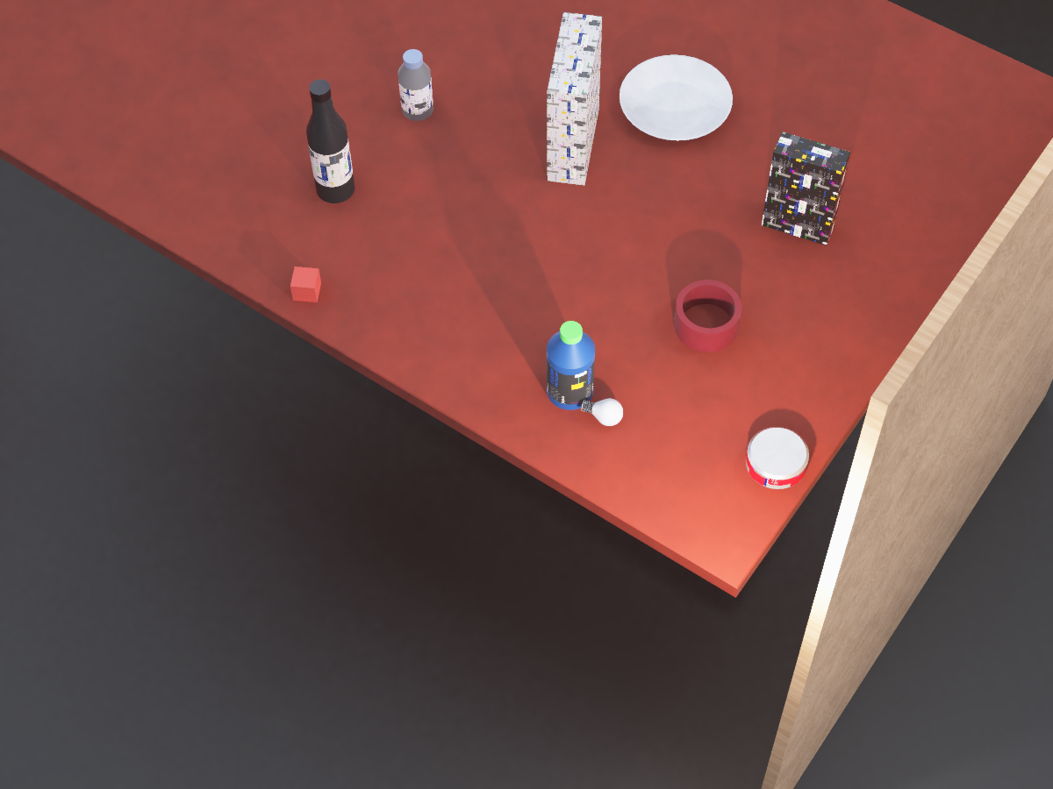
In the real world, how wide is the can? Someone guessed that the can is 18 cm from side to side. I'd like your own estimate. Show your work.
Depth ≈ 251.0 cm
Endpoints: (746, 458), (808, 458)
Span in pixels = 808 - 746 = 62 px
Focal length ≈ 1820 px
Actual span = depth · span in pixels / focal length = 251.0 · 62 / 1820 = 8.6 cm
